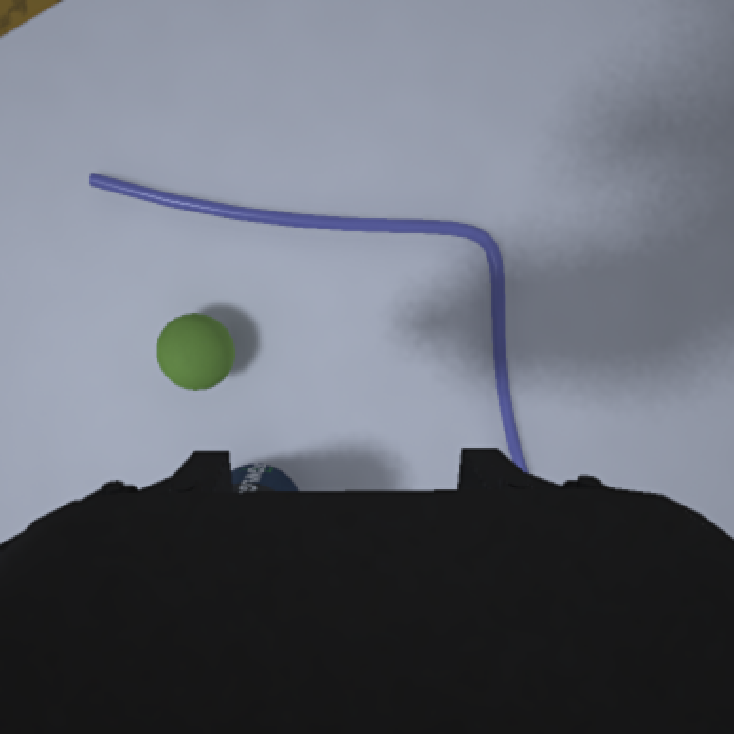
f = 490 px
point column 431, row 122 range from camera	25 cm
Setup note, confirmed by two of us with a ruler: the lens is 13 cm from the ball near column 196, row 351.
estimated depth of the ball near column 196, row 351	13 cm
